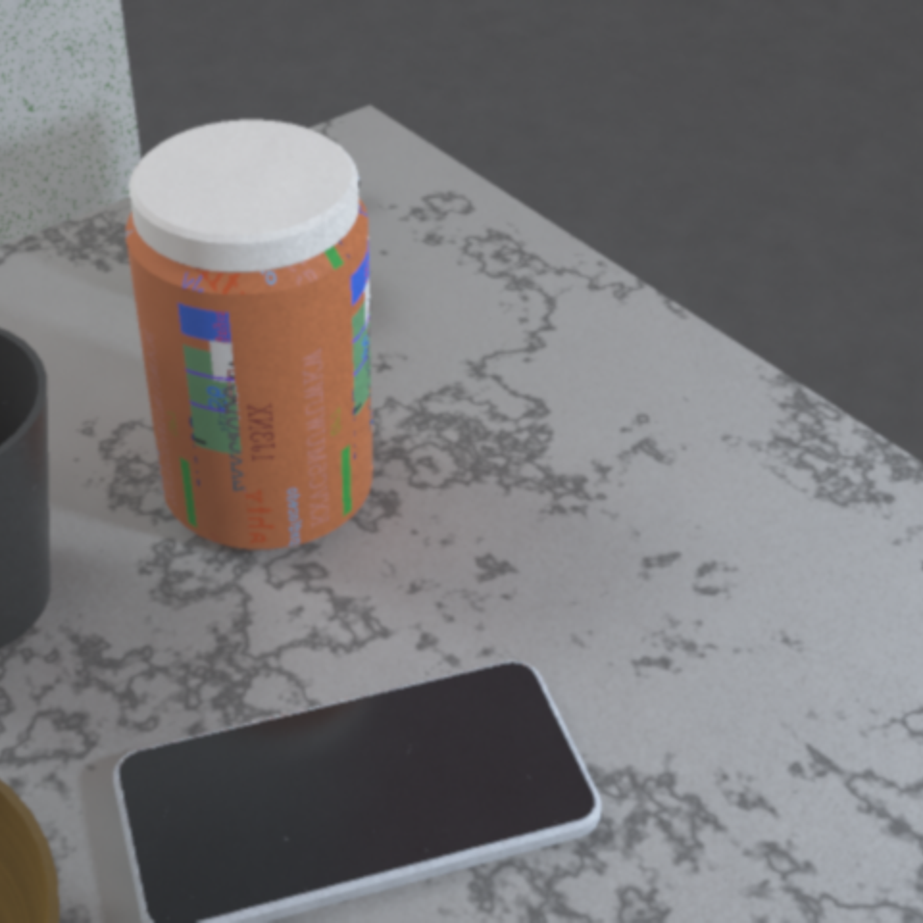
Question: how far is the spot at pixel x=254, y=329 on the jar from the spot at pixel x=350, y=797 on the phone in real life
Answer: 6in.

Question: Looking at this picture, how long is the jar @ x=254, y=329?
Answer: 6in.

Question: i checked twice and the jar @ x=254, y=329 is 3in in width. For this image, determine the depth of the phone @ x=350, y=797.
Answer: 18in.

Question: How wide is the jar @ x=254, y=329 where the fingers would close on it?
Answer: 3in.

